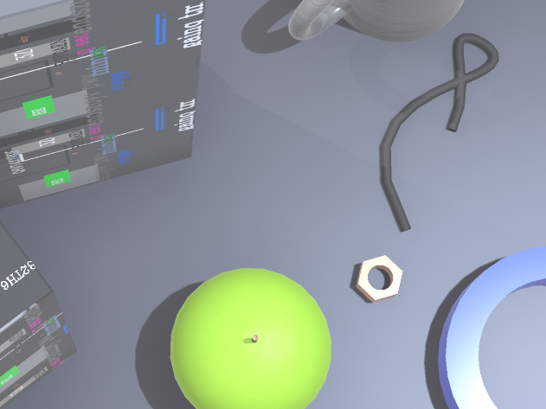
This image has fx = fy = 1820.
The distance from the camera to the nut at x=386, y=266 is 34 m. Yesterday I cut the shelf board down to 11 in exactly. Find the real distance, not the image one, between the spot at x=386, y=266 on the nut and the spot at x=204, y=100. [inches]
4.8 in
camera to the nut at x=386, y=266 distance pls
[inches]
34 m can't be right. It looks like about 34.4 in.
